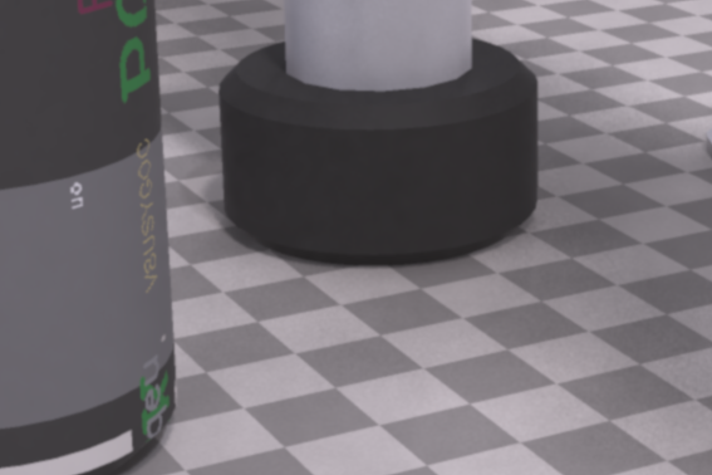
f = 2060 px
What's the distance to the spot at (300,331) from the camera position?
399 mm
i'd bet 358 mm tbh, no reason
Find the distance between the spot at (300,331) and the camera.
399 mm
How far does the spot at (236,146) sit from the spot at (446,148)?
46 mm
